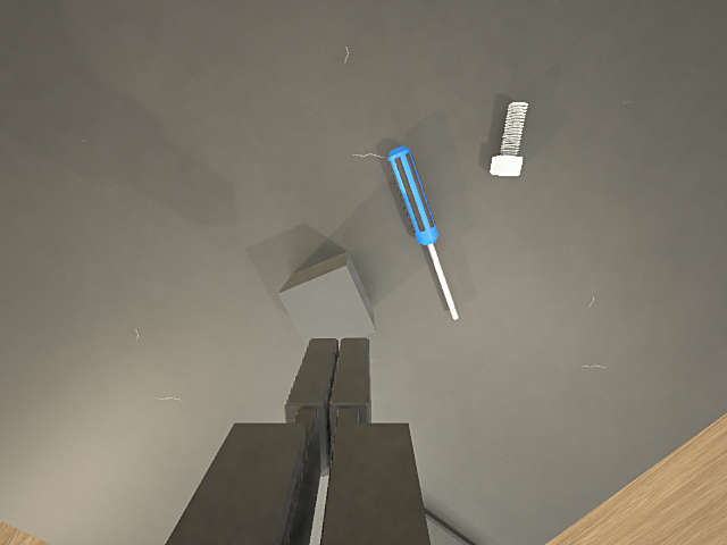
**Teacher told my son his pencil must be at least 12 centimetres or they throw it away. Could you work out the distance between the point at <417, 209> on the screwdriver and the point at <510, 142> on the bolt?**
Around 6.4 centimetres

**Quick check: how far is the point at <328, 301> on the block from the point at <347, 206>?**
Around 6.3 centimetres

